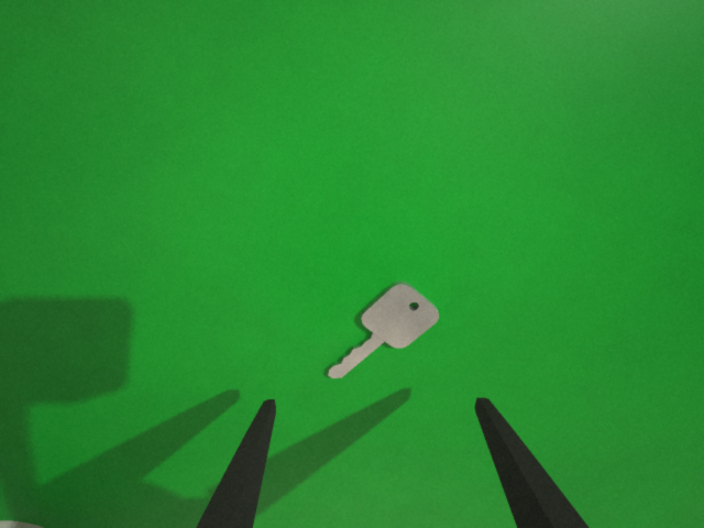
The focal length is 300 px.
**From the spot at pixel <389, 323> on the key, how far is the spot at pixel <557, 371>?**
8.5 cm

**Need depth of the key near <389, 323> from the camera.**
12.5 cm

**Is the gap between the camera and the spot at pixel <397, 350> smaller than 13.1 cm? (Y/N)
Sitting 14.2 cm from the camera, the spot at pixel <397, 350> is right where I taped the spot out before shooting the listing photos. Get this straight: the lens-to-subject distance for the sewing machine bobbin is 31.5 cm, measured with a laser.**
N

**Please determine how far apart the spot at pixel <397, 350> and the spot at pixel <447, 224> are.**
6.3 cm

